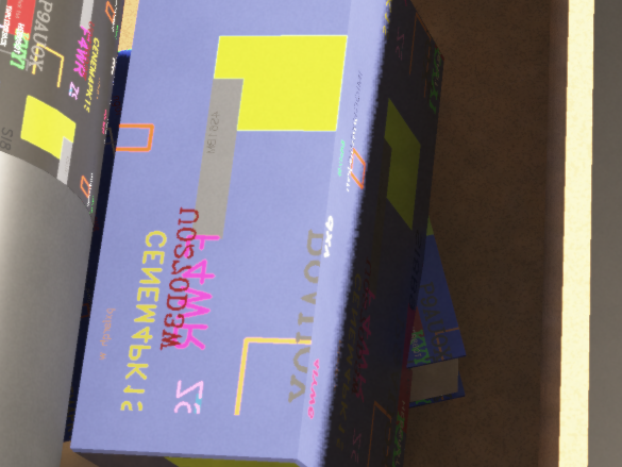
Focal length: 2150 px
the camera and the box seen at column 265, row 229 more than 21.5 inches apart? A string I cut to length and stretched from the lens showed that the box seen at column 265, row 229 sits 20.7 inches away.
no
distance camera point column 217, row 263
20.7 inches
